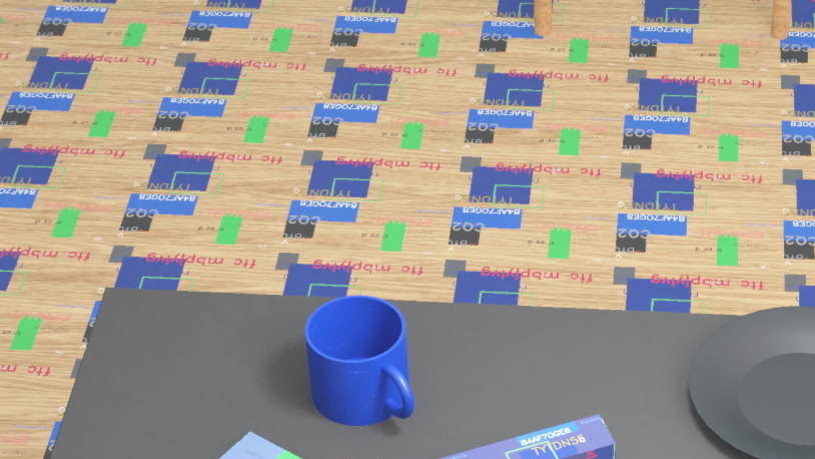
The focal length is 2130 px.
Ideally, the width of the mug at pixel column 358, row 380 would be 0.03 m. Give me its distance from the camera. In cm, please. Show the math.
Physical span ≈ 8.7 cm
Edge pixels: (308, 366), (407, 355)
Span in pixels = √((407 − 308)² + (366 − 355)²) = 100 px
Depth = focal length × physical span / span in pixels = 2130 × 8.7 / 100 = 185.3 cm
